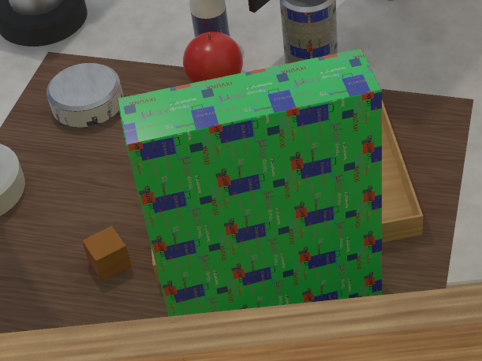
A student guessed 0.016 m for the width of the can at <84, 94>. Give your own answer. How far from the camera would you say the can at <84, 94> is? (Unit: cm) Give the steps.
Actual span ≈ 8.3 cm
Opposite edges: (50, 104), (121, 86)
Span in pixels = √((121 - 50)² + (104 - 86)²) = 73 px
Focal length ≈ 1000 px
Distance = focal length · actual span / span in pixels = 1000 · 8.3 / 73 = 113.7 cm
